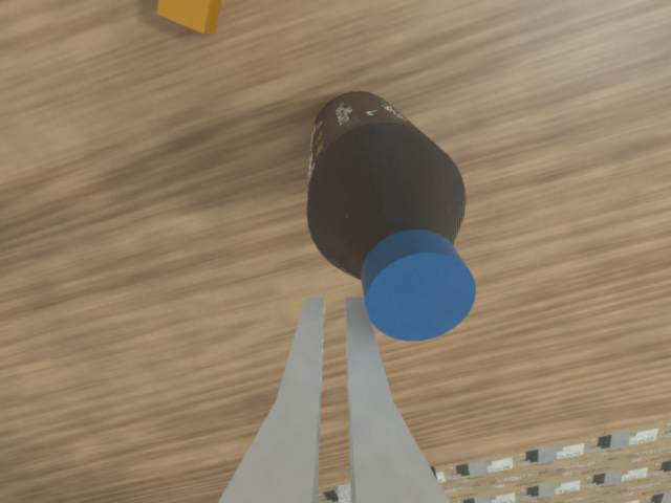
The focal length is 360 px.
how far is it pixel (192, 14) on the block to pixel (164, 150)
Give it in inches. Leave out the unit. 3.7
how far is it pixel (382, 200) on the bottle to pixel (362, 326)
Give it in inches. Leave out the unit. 1.6
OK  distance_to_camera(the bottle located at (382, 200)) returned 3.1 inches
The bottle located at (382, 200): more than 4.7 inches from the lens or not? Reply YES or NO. NO
